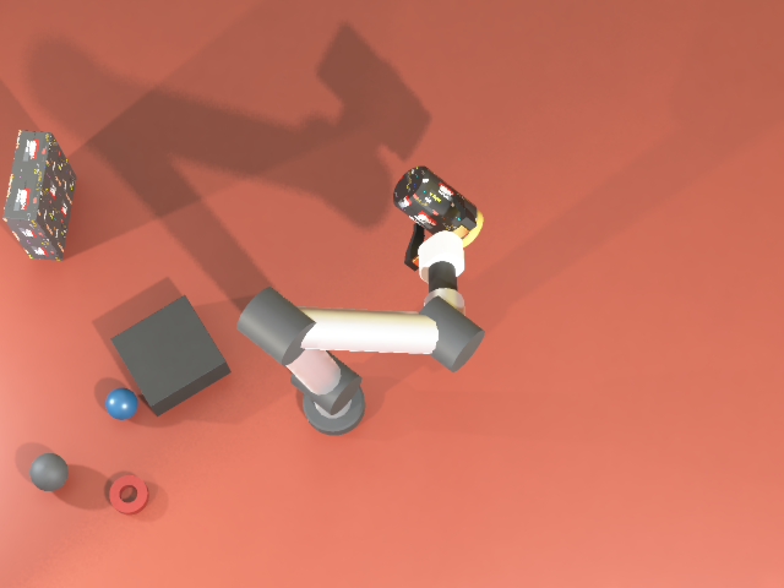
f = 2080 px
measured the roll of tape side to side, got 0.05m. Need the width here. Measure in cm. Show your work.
True size: about 5.0 cm (given)
There's nothing to calculate: the width is 5.0 cm.
